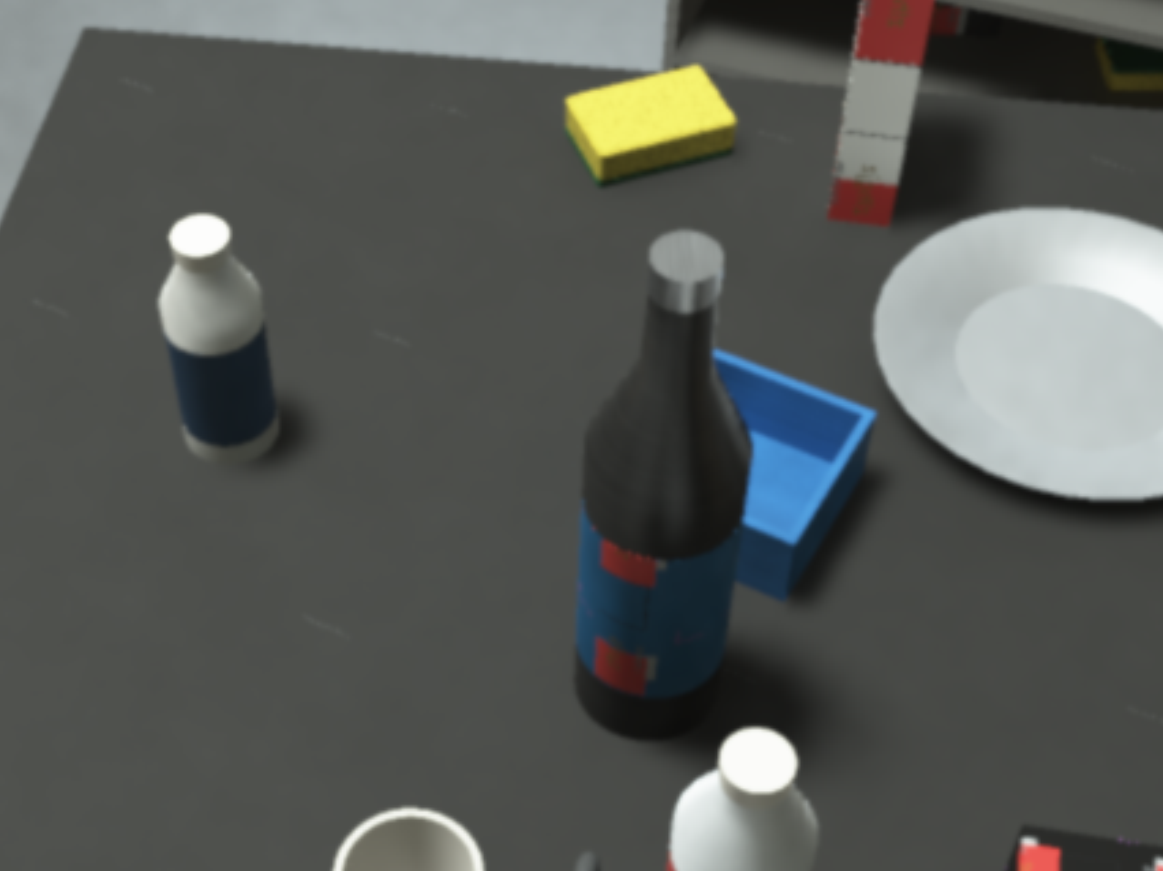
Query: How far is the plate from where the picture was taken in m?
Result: 1.168 m
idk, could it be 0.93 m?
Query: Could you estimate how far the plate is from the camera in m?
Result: 1.168 m
